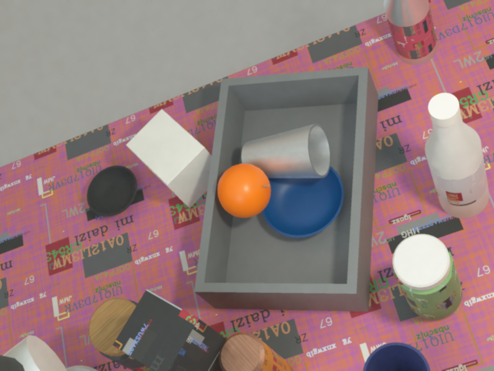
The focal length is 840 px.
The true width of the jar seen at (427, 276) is 0.06m.
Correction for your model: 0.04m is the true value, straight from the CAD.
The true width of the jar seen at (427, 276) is 0.04m.
